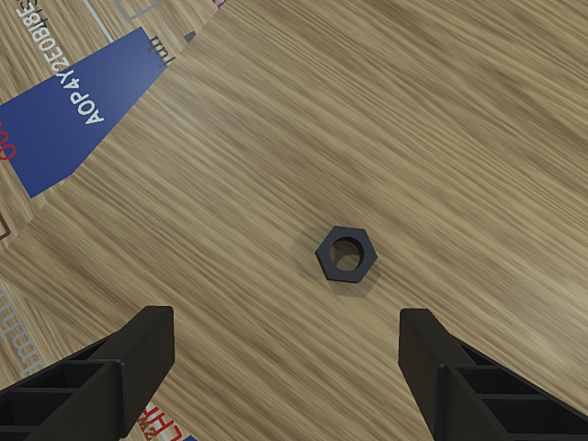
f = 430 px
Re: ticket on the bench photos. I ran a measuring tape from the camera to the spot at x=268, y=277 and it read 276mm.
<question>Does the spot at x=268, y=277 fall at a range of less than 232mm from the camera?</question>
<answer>No.</answer>
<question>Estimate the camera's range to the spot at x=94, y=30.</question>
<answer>It's 308mm away.</answer>
